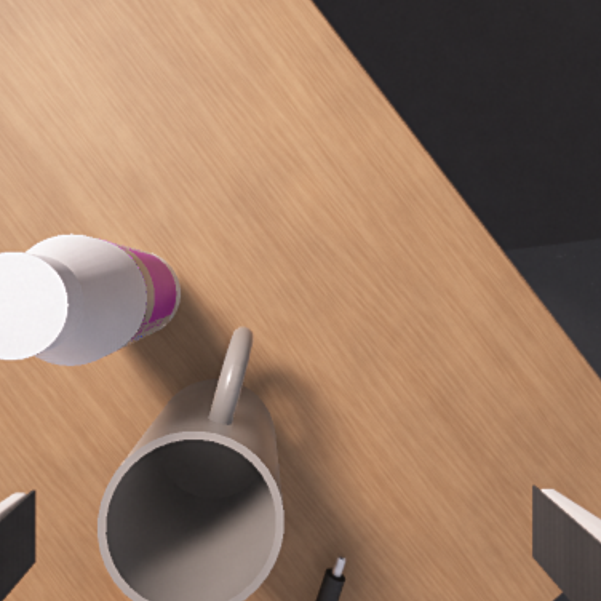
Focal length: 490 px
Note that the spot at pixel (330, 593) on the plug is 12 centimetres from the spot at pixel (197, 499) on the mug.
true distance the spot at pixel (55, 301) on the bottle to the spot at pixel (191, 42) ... 27 centimetres.
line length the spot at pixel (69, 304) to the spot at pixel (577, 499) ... 41 centimetres.
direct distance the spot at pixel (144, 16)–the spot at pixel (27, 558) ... 37 centimetres.
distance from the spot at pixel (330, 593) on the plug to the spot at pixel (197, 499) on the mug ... 12 centimetres.
